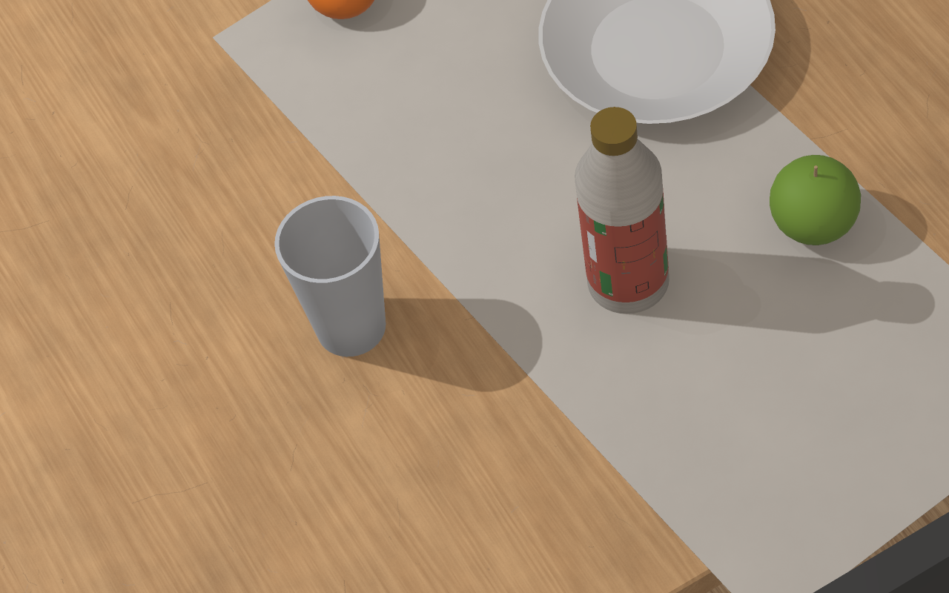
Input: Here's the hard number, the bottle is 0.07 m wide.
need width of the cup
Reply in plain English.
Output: 0.08 m wide.
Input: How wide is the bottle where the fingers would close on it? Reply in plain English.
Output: 0.07 m wide.
